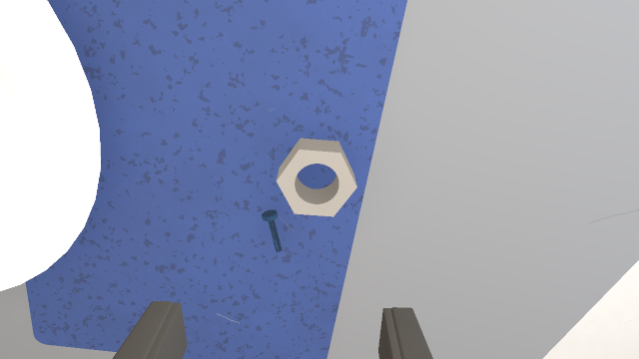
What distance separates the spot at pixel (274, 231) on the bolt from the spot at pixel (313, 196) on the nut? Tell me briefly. Around 3.6 cm.
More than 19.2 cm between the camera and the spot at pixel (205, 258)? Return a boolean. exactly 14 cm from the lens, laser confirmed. false
